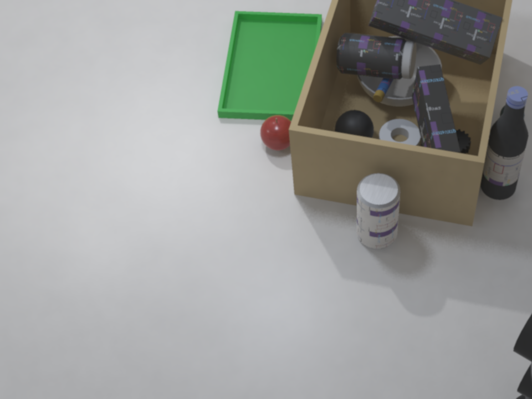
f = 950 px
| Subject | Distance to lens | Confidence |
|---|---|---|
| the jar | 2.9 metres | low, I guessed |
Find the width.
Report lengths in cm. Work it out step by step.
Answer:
Depth: about 161.9 cm
Edge pixels: (374, 76), (378, 36)
Span in pixels = sqrt((378 - 374)^2 + (76 - 36)^2) = 40 px
Physical span = depth * span in pixels / focal length = 161.9 * 40 / 950 = 6.8 cm
